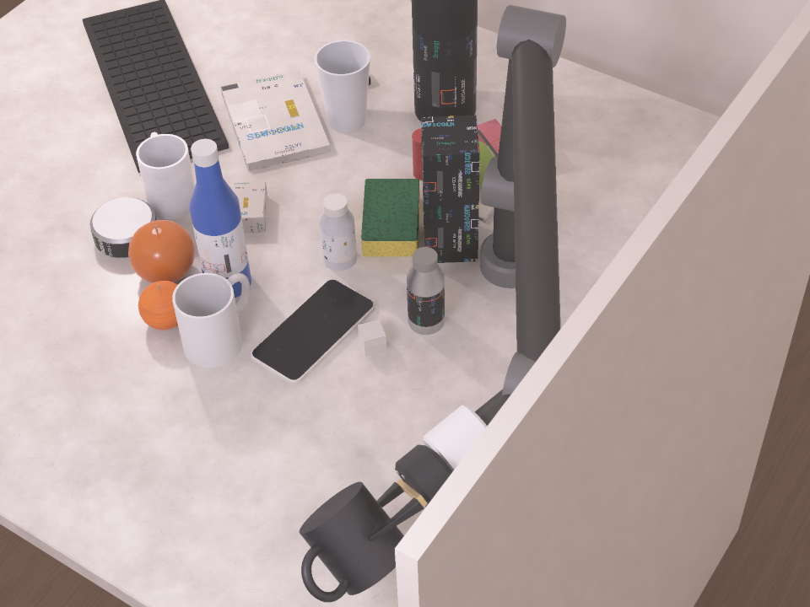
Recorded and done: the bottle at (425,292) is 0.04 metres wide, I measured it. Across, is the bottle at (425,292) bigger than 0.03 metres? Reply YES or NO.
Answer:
YES
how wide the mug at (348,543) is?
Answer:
0.09 metres
